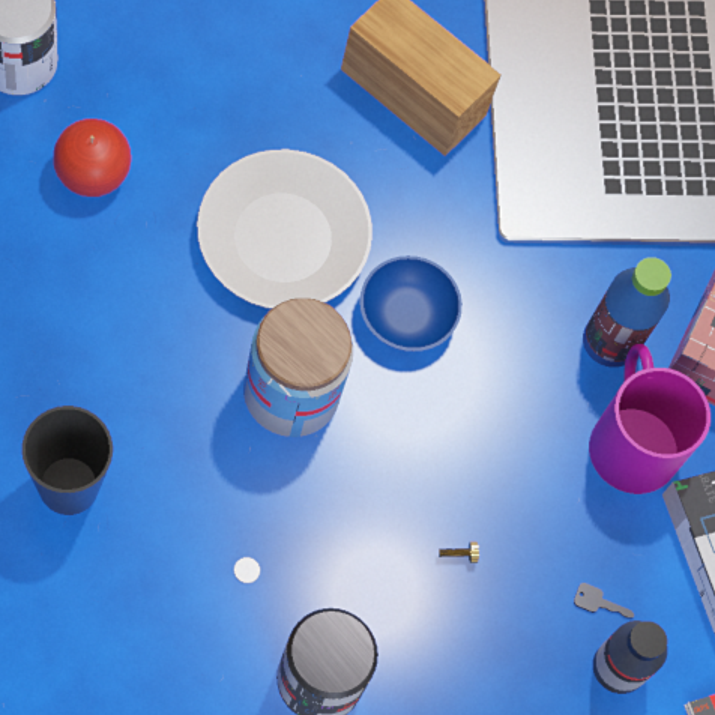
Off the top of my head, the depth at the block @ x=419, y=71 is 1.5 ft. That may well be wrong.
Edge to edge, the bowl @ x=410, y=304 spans 0.3 ft.
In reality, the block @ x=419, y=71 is 0.3 ft wide.
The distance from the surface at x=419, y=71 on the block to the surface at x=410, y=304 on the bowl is 0.7 ft.
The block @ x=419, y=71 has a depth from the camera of 6.5 ft.
